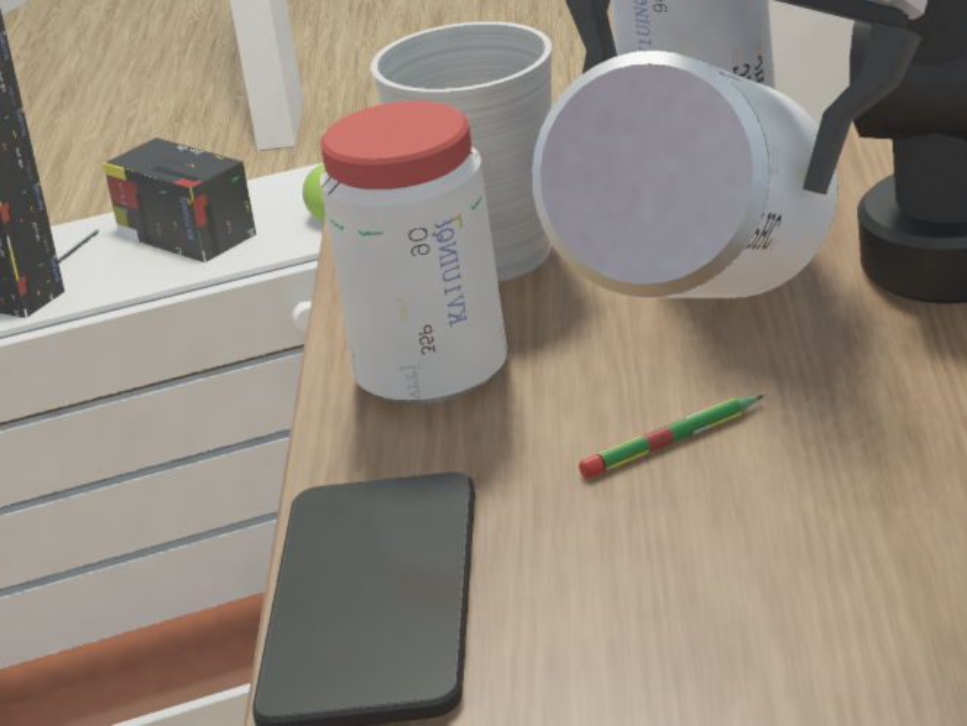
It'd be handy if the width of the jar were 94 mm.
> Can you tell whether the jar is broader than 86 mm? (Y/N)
N.
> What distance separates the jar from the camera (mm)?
Approx. 1033 mm.
